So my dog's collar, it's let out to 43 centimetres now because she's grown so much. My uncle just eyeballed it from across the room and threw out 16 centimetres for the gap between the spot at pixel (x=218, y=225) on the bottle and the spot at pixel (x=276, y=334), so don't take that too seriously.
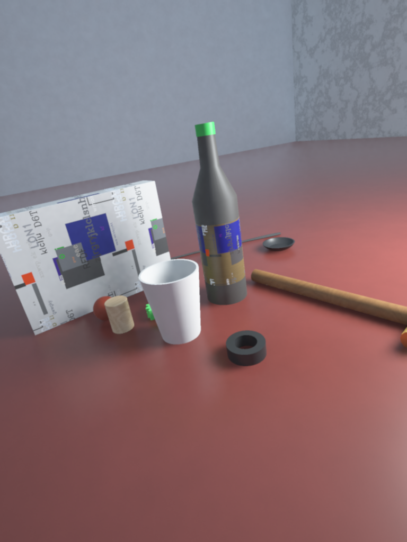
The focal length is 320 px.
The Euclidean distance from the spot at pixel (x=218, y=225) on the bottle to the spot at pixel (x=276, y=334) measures 19.3 centimetres.
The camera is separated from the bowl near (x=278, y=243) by 81.3 centimetres.
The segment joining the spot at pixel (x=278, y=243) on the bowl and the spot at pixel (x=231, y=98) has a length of 334.6 centimetres.
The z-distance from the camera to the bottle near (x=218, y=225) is 52 centimetres.
